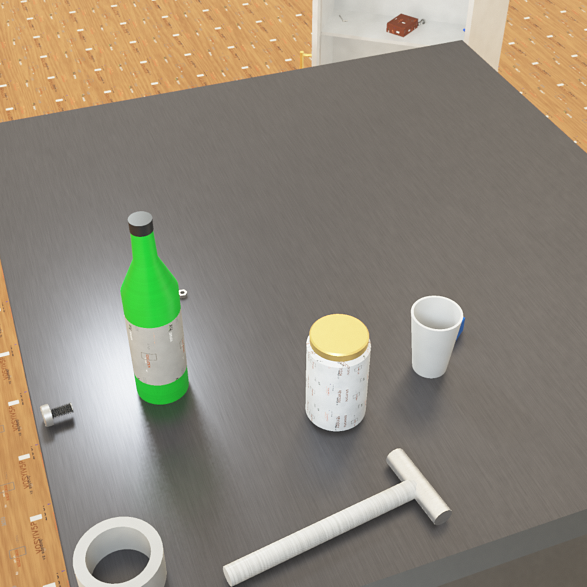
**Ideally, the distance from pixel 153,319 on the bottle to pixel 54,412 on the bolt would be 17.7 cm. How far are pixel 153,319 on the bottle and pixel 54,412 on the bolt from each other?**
21 cm.

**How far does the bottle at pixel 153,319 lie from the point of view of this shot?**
119.4 cm.

